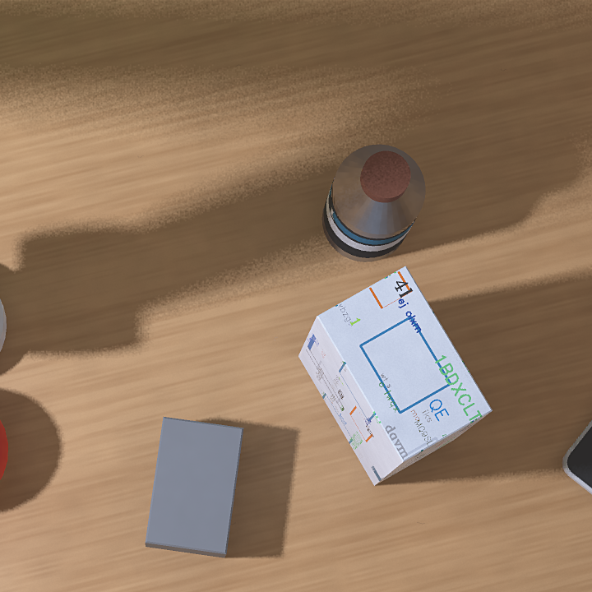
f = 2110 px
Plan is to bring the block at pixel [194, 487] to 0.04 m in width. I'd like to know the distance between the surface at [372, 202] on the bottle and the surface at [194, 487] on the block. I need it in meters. 0.22
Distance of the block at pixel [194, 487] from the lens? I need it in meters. 1.35
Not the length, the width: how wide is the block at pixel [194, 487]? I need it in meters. 0.05
